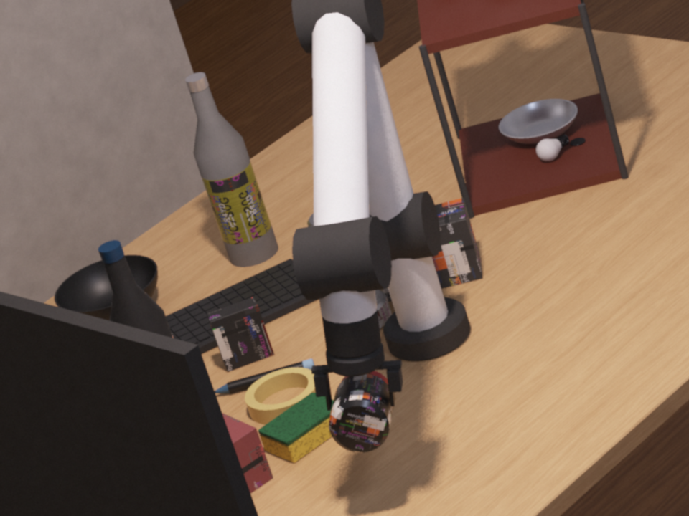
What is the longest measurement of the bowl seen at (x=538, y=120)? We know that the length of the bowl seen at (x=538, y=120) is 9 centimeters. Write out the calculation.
Actual size = 9.0 cm, as given
Answer: 9.0 cm
